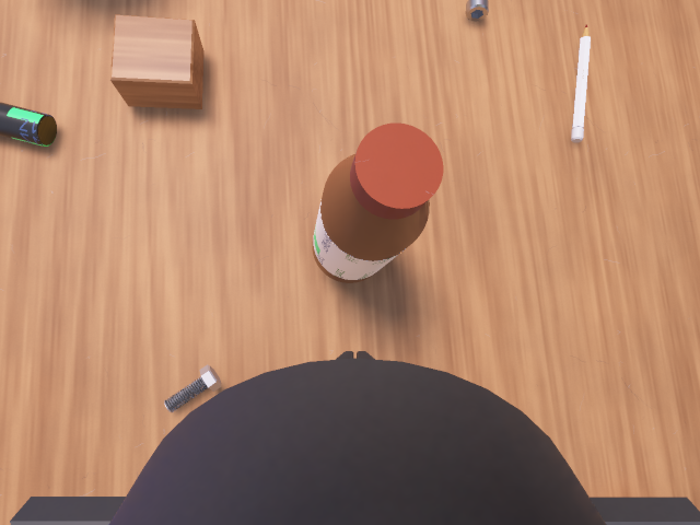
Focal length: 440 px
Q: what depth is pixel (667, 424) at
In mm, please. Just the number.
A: 280
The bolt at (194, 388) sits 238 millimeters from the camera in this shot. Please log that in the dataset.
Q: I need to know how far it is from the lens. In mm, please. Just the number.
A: 238
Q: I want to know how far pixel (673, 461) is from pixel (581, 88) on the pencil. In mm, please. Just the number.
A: 251
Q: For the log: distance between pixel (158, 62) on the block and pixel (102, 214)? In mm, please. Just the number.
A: 92
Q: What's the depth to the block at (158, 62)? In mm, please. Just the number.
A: 245
